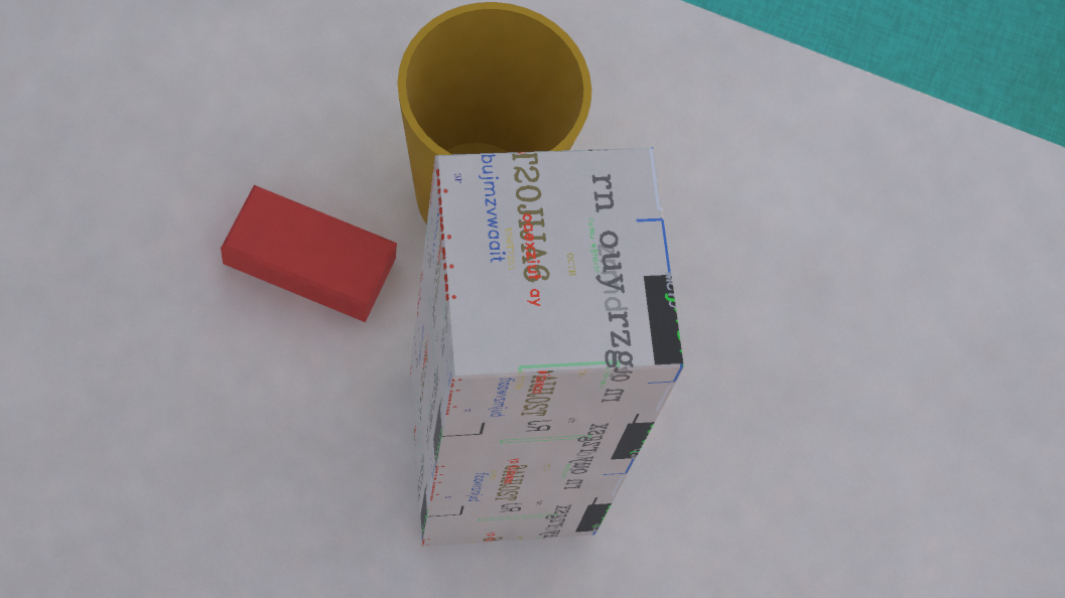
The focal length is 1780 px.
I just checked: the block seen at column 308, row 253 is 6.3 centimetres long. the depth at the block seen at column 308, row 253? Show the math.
Real size ≈ 6.3 cm, as given
Opposite edges: (235, 222), (383, 283)
Size in pixels = √((383 − 235)² + (283 − 222)²) = 160 px
Distance = focal length × real size / size in pixels = 1780 × 6.3 / 160 = 70.1 cm
